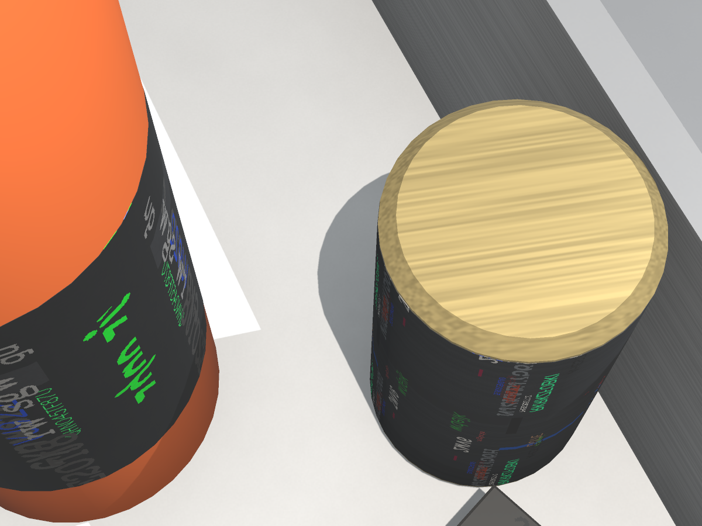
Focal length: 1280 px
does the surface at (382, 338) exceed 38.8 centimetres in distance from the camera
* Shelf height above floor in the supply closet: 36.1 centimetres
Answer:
No
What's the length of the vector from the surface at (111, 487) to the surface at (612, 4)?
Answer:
Approximately 24.1 centimetres.
